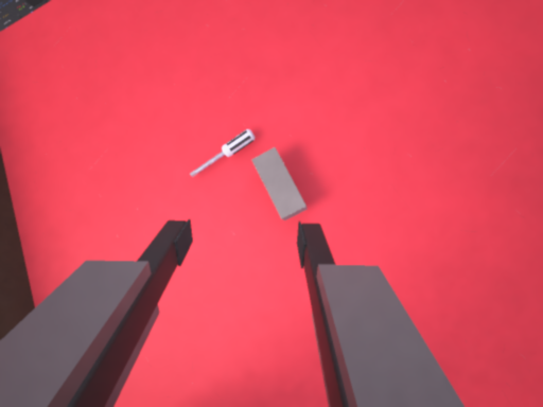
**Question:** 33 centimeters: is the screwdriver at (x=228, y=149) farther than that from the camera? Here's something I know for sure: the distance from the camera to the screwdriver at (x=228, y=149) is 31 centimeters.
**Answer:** No.

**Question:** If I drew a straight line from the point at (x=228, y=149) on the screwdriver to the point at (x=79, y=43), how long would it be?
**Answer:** 32 centimeters.

